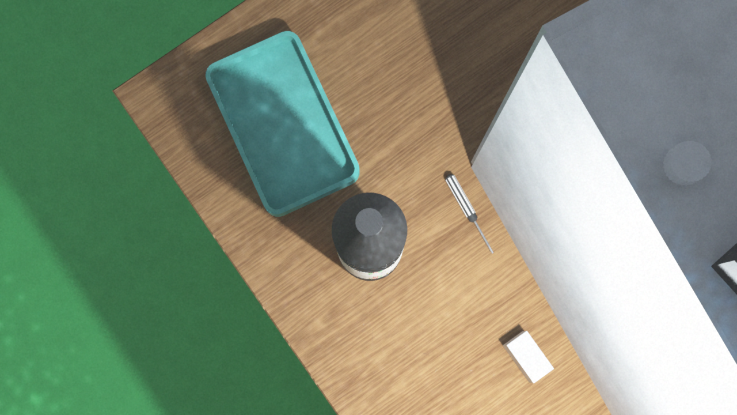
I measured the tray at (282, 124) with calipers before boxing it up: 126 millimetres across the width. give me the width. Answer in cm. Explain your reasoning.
Real span ≈ 12.6 cm (from the question)
There's nothing to calculate: the width is 12.6 cm.
